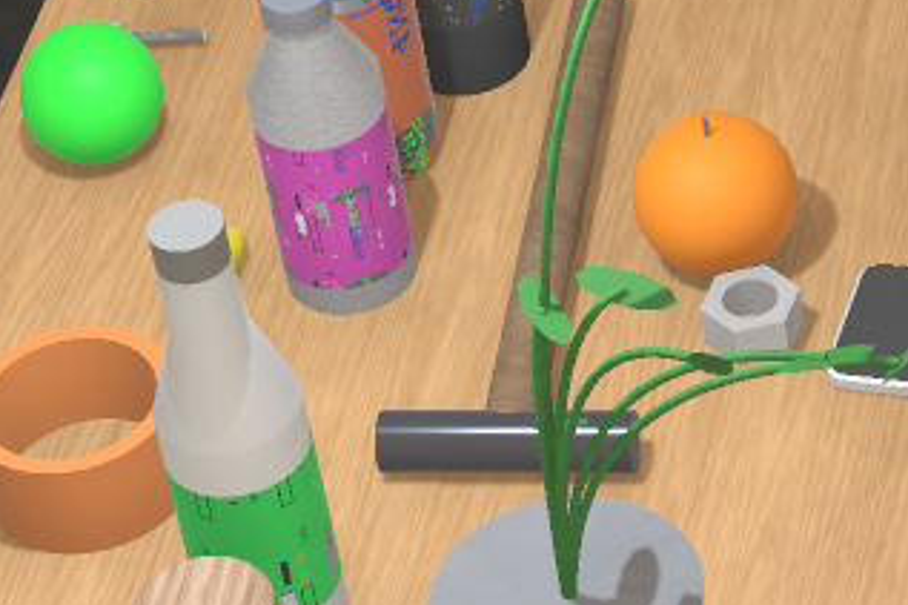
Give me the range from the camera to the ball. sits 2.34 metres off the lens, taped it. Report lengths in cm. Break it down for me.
Depth ≈ 234.0 cm (your figure)
Answer: 234.0 cm
